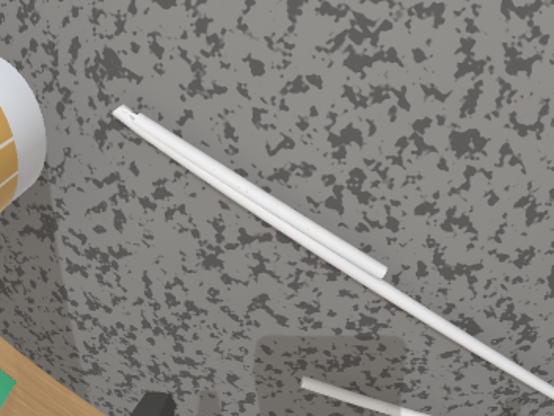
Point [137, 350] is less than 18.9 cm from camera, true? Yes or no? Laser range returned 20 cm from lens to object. no
